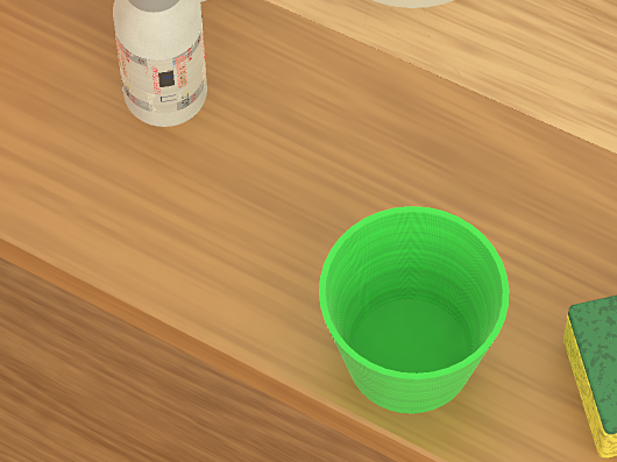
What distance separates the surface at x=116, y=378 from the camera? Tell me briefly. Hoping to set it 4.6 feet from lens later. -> Approximately 7.1 feet.
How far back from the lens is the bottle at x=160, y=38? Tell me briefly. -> Around 4.5 feet.
